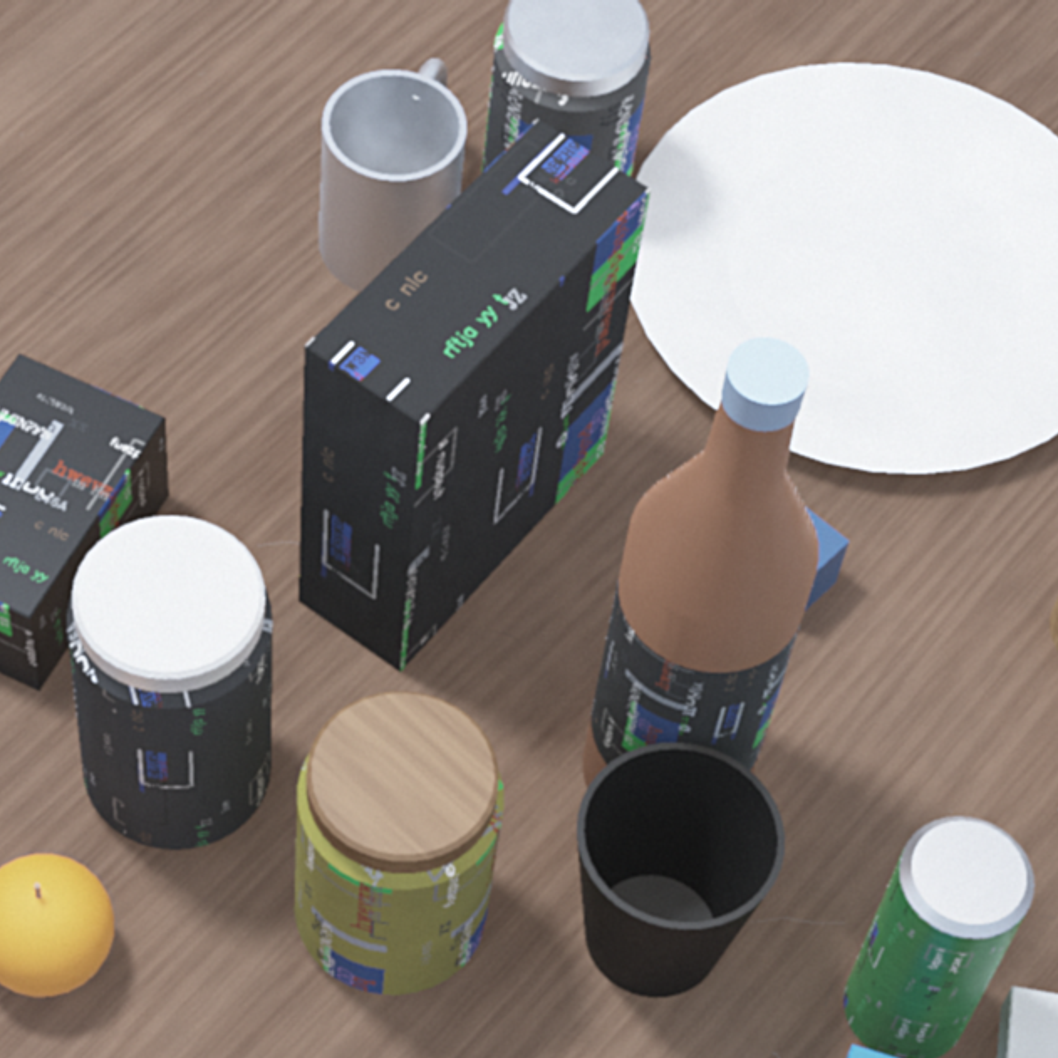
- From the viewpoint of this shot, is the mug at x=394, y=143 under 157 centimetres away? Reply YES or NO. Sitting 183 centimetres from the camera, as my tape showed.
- NO.
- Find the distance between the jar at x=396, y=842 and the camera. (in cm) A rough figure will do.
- Along the camera's viewing axis, the jar at x=396, y=842 is 144 centimetres out.
